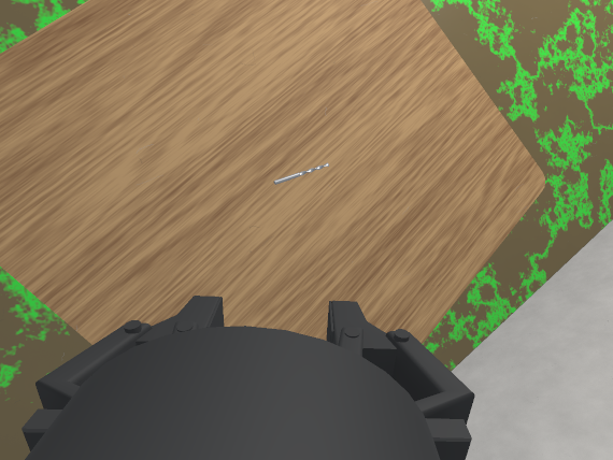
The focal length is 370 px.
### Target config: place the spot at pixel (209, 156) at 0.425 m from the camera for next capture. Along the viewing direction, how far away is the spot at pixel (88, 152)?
approximately 0.319 m

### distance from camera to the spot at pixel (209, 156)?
approximately 0.349 m

